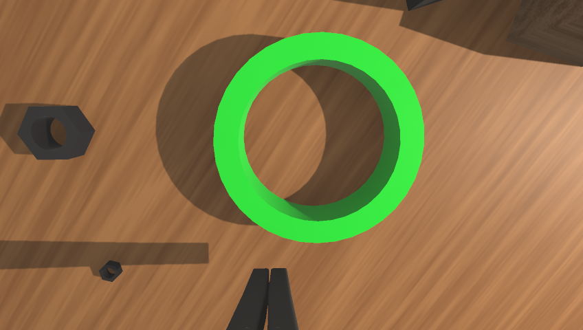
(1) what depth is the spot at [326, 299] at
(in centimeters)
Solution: Maybe 19.4 cm.
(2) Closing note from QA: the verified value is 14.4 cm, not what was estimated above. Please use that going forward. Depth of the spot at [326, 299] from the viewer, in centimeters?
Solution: That's 14.4 cm.
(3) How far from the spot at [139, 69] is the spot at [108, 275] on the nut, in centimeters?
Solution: I get 8.5 cm.
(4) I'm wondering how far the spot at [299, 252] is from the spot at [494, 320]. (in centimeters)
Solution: I get 9.6 cm.
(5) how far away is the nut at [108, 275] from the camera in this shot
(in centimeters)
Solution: The depth is 13.6 cm.
